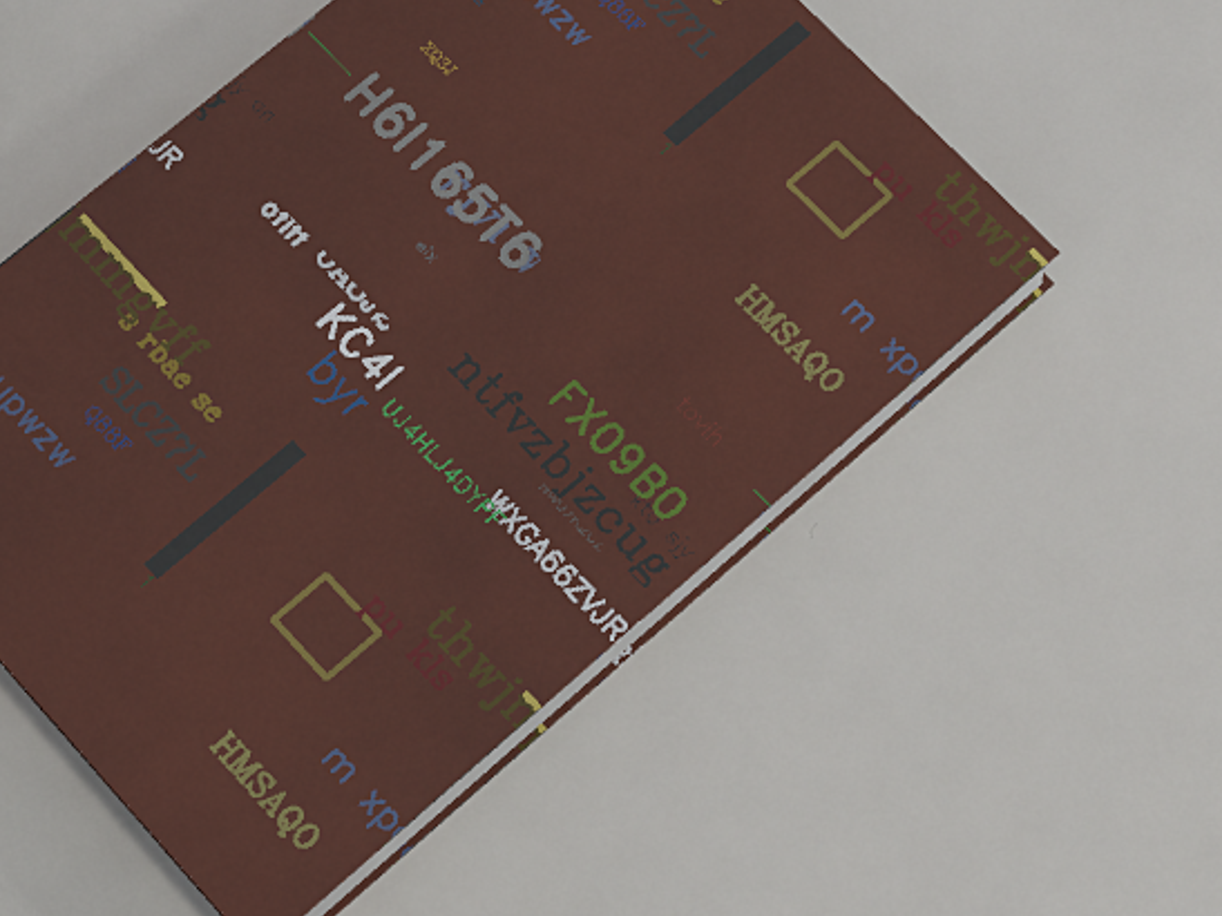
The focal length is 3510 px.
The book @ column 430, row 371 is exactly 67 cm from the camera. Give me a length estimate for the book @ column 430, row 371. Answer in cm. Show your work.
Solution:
Distance from the camera = 67.0 cm (from the question)
Edge pixels: (34, 699), (814, 16)
Size in the image = √((814 − 34)² + (699 − 16)²) = 1037 px
Real size = distance from the camera × size in the image ÷ focal length = 67.0 × 1037 ÷ 3510 = 19.8 cm
